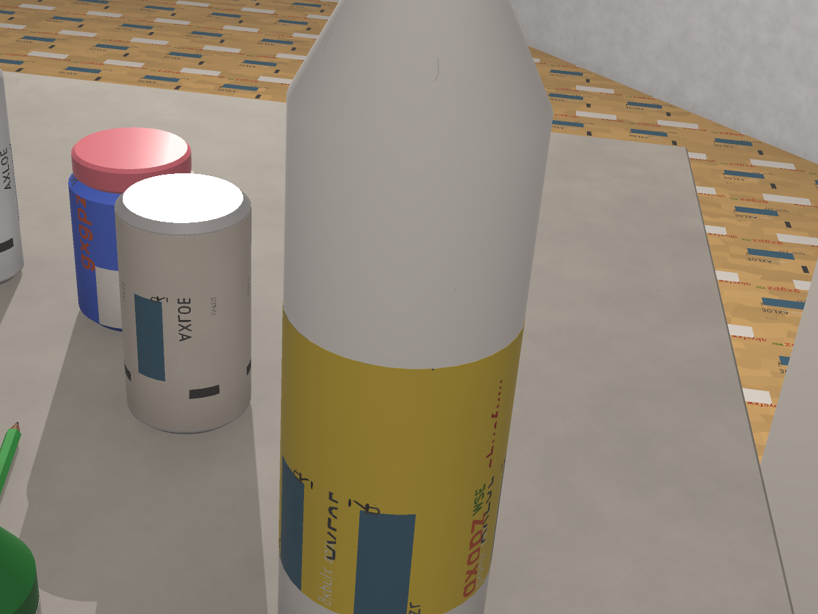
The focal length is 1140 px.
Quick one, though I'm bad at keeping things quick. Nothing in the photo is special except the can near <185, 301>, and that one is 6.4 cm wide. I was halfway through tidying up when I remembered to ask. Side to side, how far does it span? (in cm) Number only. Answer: 6.4
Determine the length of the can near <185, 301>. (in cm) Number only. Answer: 13.3
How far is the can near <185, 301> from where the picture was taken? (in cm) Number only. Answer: 54.8
